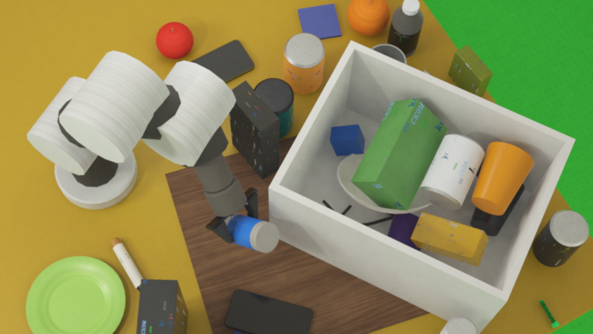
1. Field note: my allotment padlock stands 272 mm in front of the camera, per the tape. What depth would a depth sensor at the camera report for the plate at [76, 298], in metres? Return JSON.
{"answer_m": 1.59}
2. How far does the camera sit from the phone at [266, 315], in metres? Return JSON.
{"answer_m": 1.58}
